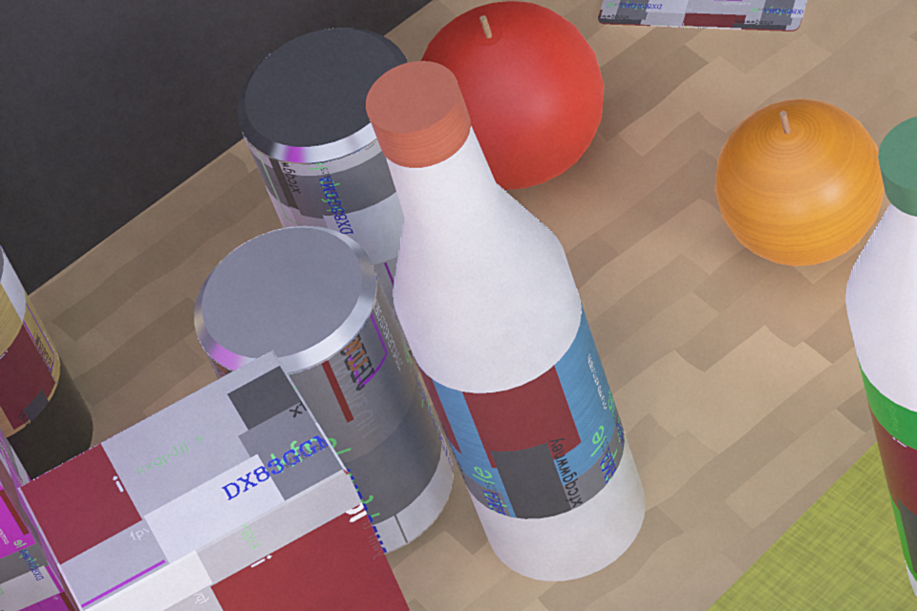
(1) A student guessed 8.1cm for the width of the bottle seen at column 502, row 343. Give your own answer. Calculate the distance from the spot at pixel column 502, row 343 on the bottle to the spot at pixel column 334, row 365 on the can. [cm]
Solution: Approx. 7.3 centimetres
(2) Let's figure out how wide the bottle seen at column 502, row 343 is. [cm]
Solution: Approx. 5.9 centimetres
